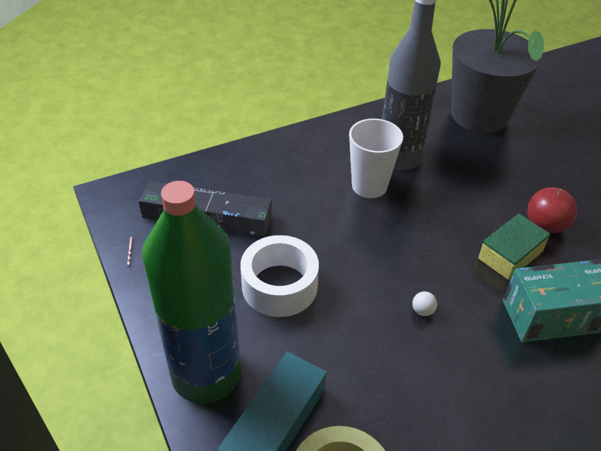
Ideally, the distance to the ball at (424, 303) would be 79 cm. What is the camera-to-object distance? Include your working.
Real span: about 3.2 cm
Endpoints: (412, 303), (436, 303)
Span in the image = 436 - 412 = 24 px
Focal length: about 660 px
Distance = focal length * real span / span in the image = 660 * 3.2 / 24 = 88.0 cm
